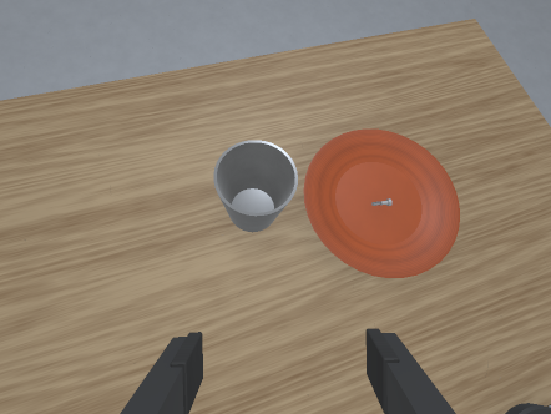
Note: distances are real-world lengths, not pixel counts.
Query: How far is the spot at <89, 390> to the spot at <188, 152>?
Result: 11 in
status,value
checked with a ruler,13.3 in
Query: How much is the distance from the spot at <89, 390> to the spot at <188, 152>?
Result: 13.3 in
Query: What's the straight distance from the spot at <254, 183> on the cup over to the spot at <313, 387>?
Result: 11.1 in
